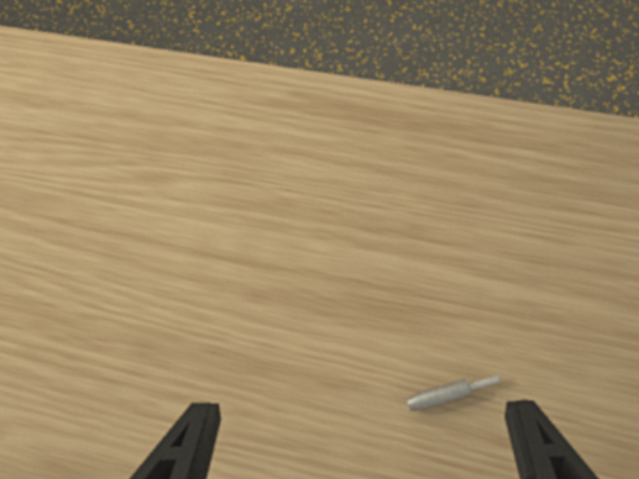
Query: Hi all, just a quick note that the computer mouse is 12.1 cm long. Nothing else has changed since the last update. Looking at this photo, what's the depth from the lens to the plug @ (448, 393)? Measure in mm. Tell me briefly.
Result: Estimated at 338 millimeters.
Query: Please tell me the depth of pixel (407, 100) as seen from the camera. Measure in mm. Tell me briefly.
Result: About 411 millimeters from the camera.
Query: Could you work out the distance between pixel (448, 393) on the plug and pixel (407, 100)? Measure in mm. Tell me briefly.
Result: Straight line: 191 millimeters.
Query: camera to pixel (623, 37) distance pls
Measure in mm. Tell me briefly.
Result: It's 1296 millimeters away.
